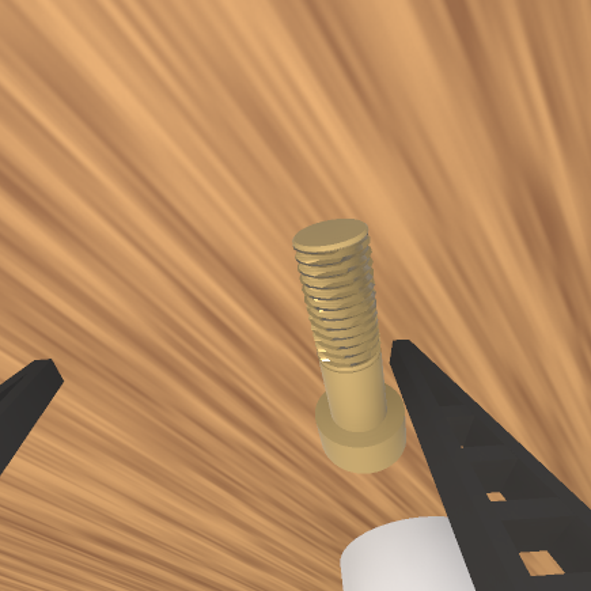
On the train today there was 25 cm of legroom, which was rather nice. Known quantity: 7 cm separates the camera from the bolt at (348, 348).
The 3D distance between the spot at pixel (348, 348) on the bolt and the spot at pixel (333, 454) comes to 3 cm.
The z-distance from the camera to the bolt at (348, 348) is 7 cm.
